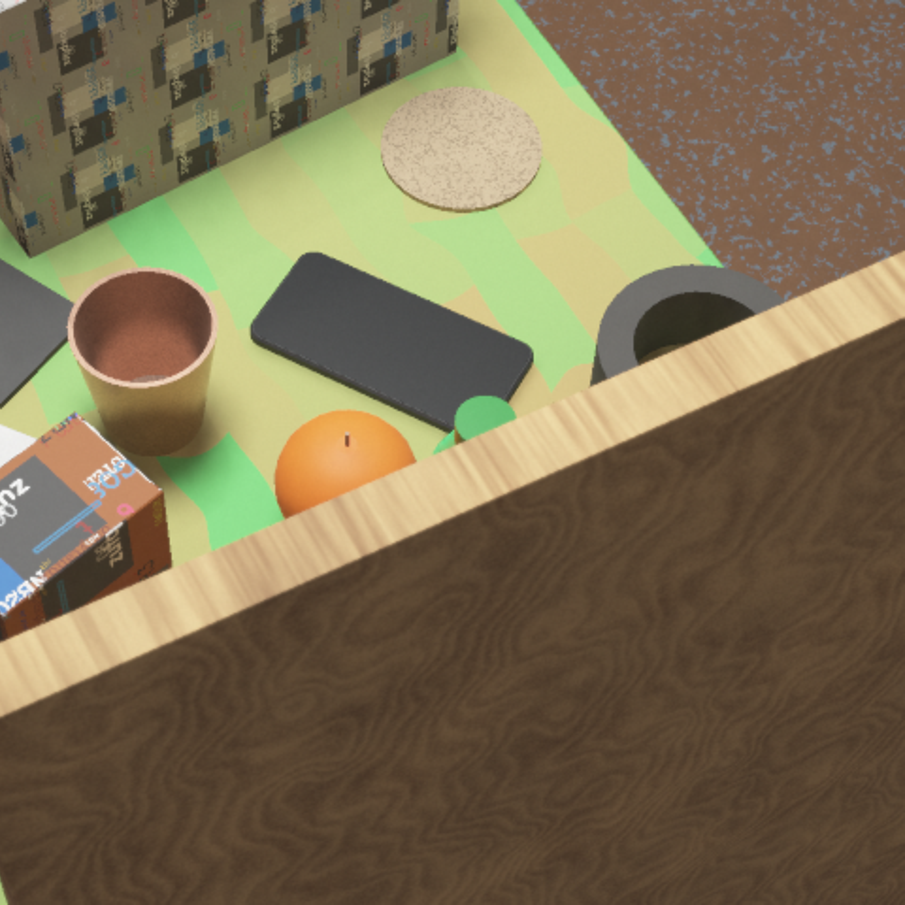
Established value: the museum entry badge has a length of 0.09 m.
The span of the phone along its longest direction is 0.15 m.
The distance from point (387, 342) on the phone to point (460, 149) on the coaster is 0.15 m.
